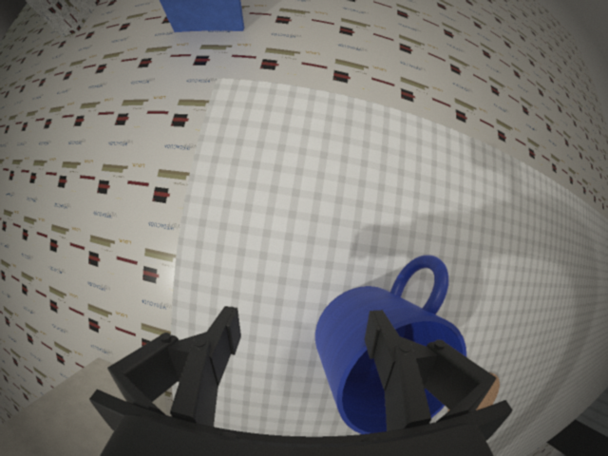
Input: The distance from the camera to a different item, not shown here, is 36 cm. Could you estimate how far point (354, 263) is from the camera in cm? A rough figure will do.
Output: 21 cm
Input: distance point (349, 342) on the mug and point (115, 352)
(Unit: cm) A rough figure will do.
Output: 148 cm
